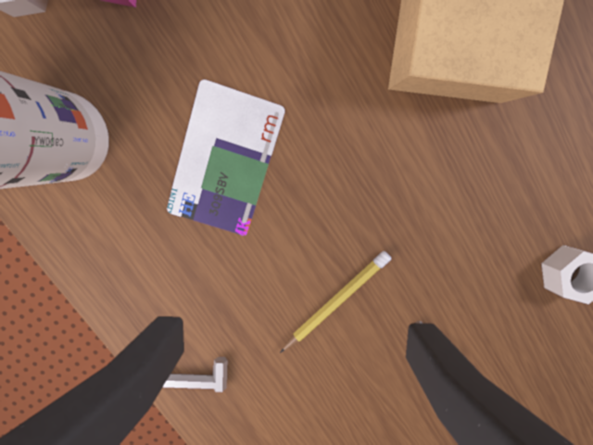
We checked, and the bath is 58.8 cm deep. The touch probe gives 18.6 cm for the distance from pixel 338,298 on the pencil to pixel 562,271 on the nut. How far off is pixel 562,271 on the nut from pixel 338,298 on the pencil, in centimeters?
18.6 cm.

